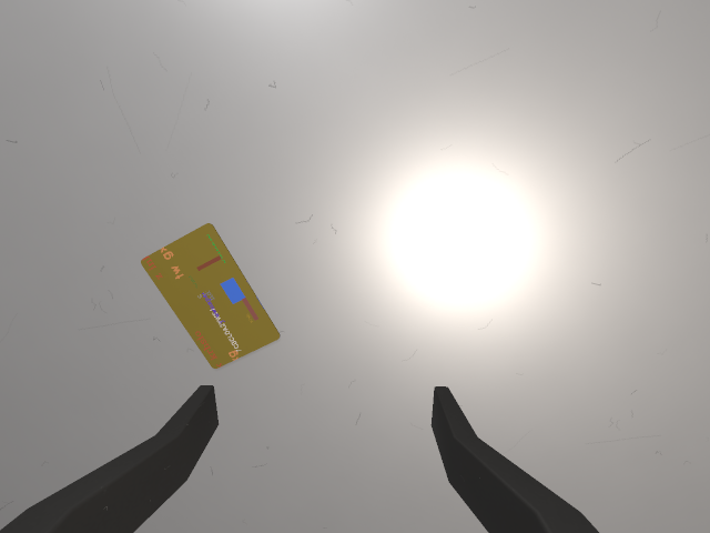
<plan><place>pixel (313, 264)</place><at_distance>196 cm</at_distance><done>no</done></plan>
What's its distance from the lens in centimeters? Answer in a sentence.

Relative to the camera, pixel (313, 264) sits at a depth of 19.7 cm.

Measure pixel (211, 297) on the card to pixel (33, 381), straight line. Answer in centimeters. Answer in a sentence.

In the real scene, pixel (211, 297) on the card and pixel (33, 381) are separated by 14.8 cm, point to point.

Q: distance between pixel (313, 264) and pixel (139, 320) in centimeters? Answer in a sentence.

The direct distance between pixel (313, 264) and pixel (139, 320) works out to 12.3 cm.

